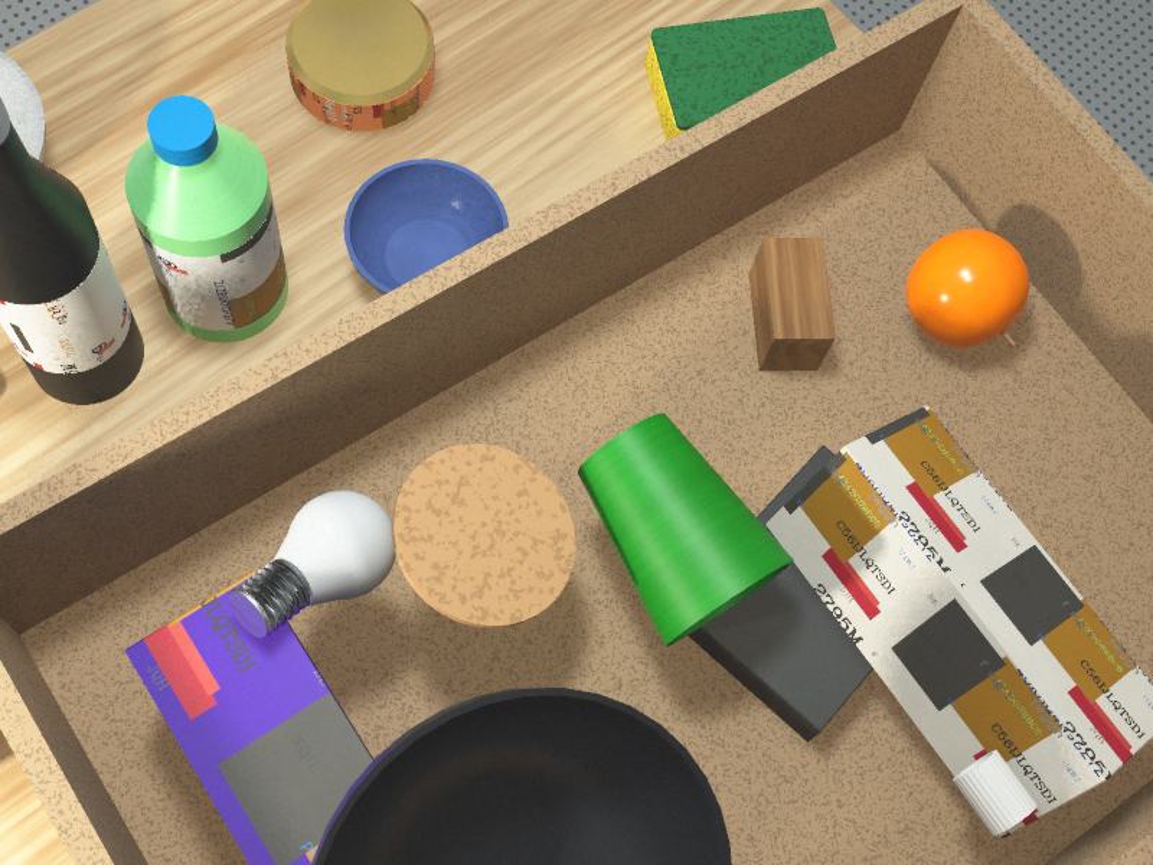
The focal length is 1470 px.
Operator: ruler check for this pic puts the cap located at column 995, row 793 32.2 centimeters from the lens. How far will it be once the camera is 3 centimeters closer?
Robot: 29.2 centimeters.
